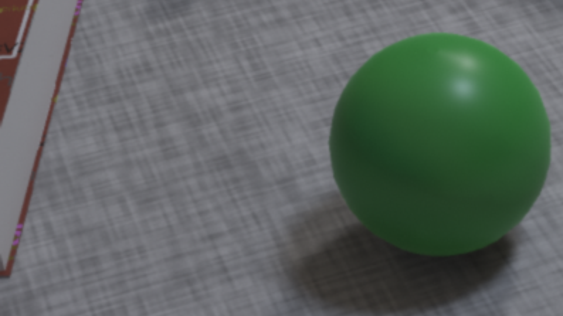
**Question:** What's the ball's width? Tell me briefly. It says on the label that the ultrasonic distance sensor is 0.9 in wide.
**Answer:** Around 2.2 in, I'd say.

